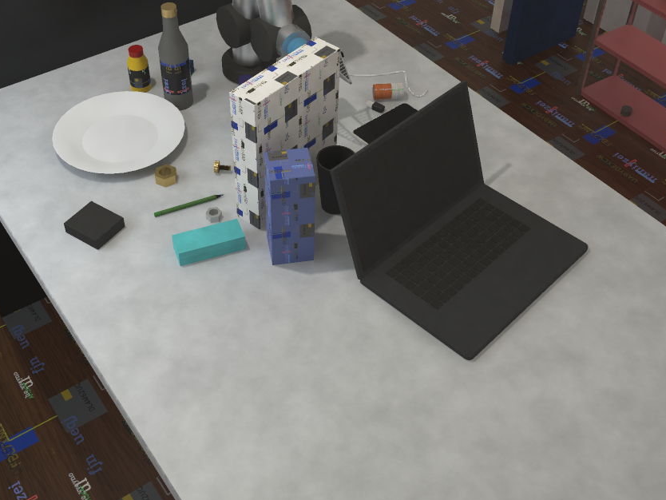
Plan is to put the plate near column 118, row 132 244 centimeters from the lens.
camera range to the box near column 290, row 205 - 143 centimeters
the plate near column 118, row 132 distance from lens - 179 centimeters
